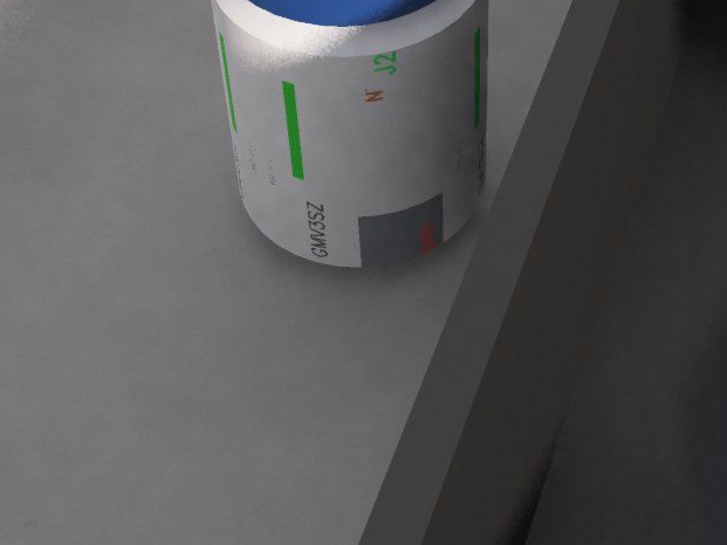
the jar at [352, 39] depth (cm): 38
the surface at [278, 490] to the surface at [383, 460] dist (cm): 3
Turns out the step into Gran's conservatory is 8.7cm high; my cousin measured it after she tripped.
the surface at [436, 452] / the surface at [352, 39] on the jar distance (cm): 14
